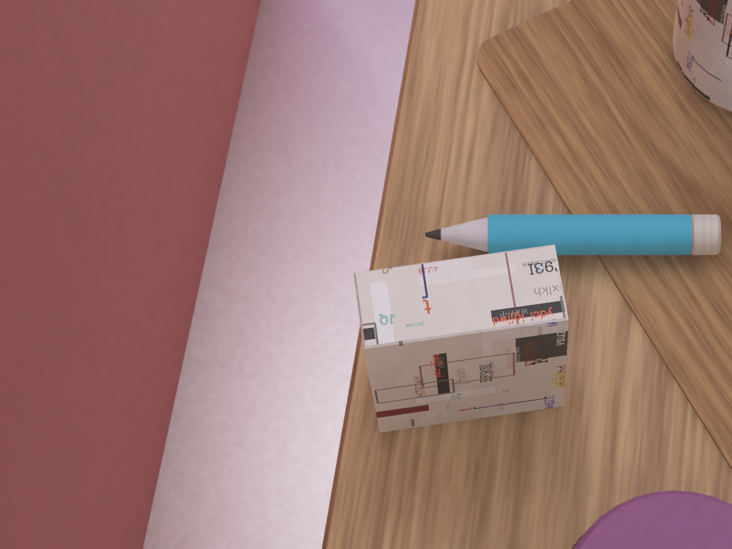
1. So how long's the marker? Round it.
I'd say 12 cm.
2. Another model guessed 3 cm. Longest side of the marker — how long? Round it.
Roughly 12 cm at its longest.
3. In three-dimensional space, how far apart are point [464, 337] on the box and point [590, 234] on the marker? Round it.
Around 11 cm, point to point.
